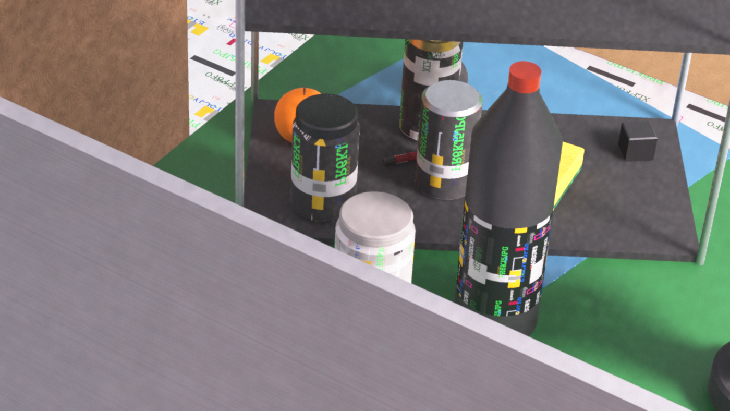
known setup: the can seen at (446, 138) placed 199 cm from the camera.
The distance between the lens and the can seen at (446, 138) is 199 cm.
